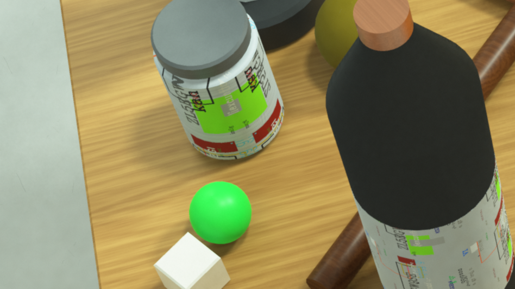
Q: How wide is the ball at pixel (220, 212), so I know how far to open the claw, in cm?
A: 4.2 cm
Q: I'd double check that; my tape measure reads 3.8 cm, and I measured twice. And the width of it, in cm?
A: 3.8 cm
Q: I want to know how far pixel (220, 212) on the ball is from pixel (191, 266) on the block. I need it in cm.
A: 3.8 cm
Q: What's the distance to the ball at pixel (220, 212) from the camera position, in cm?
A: 111.9 cm
